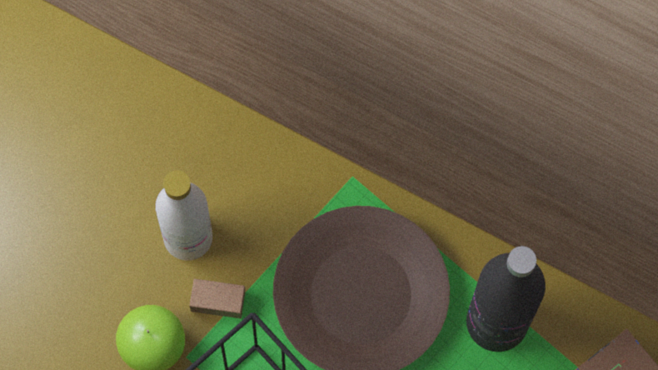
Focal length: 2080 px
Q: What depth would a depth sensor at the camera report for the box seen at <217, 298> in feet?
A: The depth of the box seen at <217, 298> is 8.2 feet.
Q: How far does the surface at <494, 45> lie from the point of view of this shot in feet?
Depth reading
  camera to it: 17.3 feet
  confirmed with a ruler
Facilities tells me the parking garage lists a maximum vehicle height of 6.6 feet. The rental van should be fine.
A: The depth at the surface at <494, 45> is 17.3 feet.
